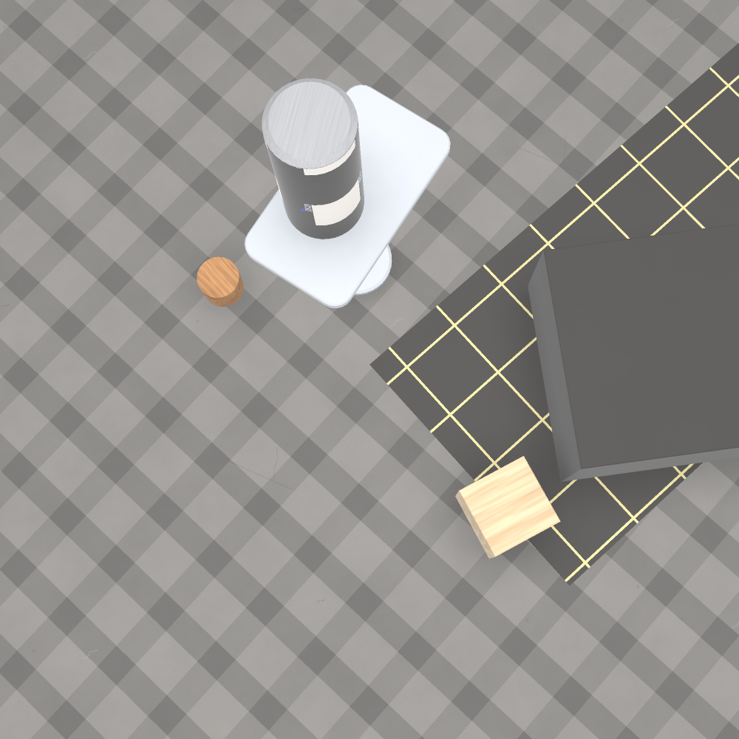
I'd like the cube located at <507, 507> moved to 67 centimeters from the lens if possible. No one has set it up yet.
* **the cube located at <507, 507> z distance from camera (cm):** 80
